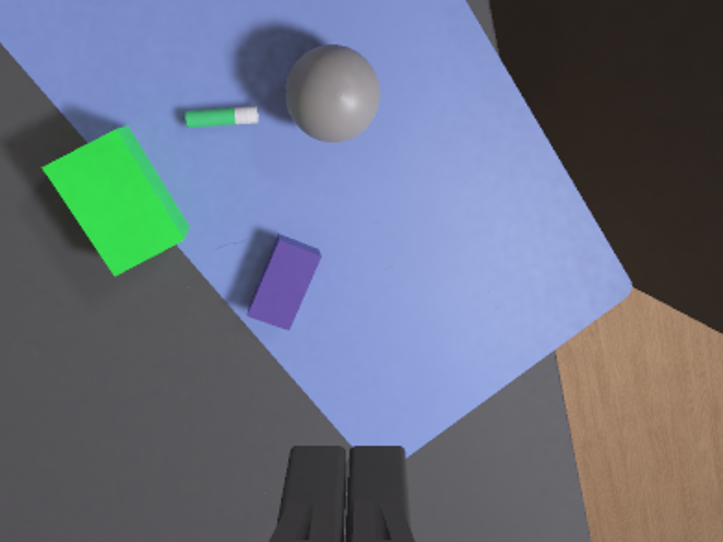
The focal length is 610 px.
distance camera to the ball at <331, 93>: 336 millimeters
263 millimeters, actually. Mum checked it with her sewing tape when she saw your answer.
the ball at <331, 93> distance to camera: 263 millimeters
